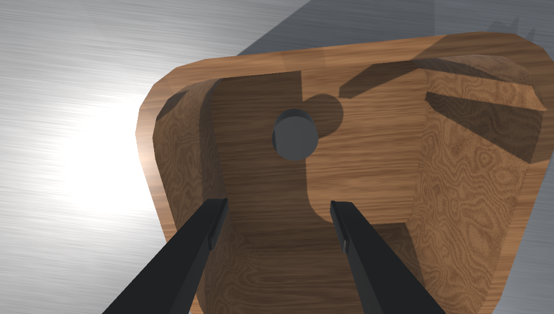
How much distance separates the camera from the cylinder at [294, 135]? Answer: Roughly 15.5 cm
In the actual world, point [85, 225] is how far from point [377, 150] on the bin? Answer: Roughly 26.1 cm
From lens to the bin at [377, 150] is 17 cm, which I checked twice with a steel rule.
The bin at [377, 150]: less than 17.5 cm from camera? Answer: Yes
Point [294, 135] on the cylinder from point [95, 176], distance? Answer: Roughly 16.1 cm
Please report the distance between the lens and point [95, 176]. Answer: Roughly 19.1 cm
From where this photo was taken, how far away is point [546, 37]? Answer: Roughly 14.2 cm
